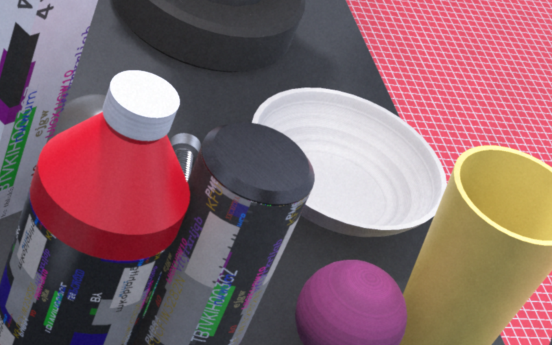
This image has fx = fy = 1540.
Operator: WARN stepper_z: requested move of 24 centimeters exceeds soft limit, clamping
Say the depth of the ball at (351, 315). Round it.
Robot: about 75 centimeters
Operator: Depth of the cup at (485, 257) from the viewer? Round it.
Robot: about 75 centimeters
